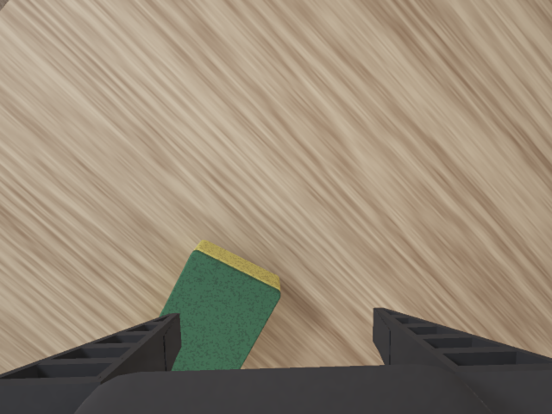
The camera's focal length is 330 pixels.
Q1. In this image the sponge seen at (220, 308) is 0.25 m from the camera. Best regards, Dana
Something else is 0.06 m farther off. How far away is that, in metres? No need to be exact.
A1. 0.31

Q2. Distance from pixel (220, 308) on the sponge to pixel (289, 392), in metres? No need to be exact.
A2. 0.18

